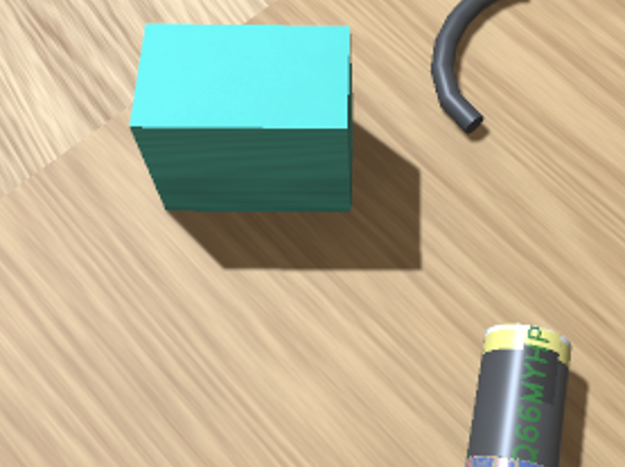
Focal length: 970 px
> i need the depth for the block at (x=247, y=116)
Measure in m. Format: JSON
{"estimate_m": 0.225}
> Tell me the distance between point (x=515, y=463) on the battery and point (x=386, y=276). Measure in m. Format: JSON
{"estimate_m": 0.062}
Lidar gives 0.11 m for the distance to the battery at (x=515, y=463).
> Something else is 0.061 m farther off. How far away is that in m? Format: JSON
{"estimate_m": 0.171}
